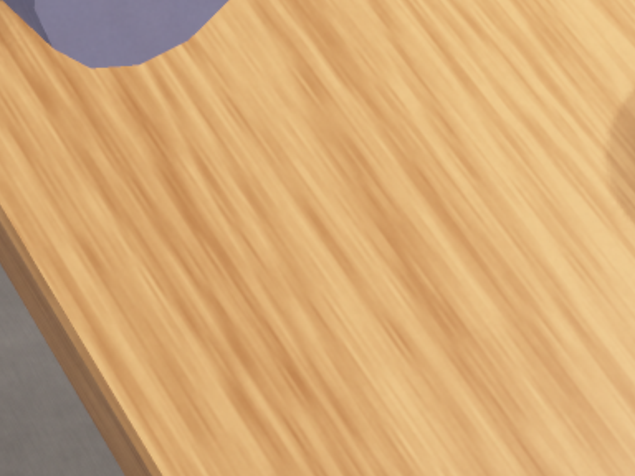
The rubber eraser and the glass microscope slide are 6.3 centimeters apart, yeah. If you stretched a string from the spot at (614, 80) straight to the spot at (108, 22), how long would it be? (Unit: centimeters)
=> 32.1 centimeters
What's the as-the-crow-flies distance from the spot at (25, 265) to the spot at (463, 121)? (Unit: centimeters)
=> 13.5 centimeters
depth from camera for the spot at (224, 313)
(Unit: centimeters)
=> 89.6 centimeters
